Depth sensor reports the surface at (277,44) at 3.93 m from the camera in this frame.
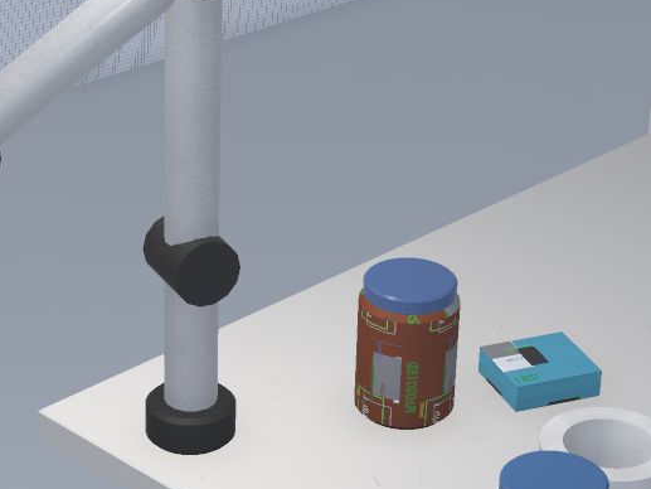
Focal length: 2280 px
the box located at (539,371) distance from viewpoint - 1.53 m
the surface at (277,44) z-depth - 3.93 m
